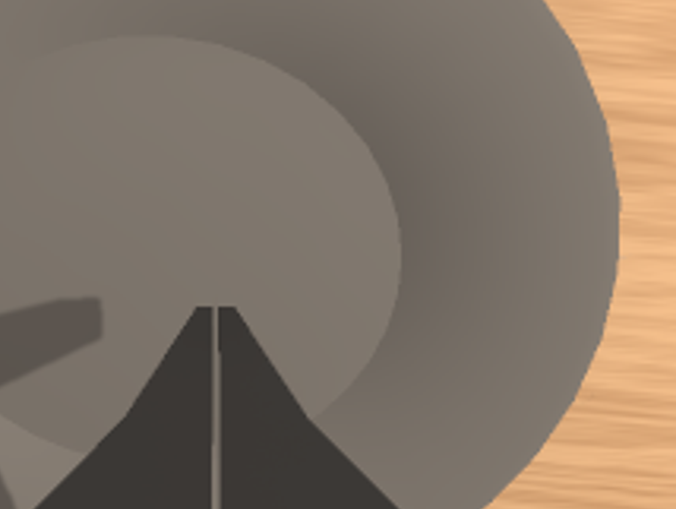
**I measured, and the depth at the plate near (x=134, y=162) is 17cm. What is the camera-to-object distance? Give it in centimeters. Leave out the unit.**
17

